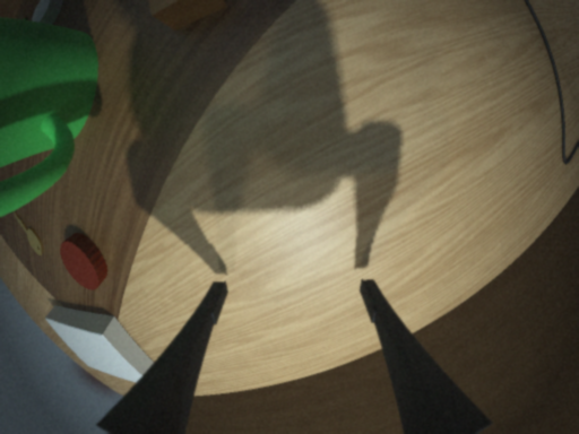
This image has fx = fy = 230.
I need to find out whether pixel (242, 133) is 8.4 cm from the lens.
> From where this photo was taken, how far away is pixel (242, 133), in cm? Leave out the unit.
8.8
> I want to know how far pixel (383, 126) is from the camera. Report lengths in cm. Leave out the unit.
8.7
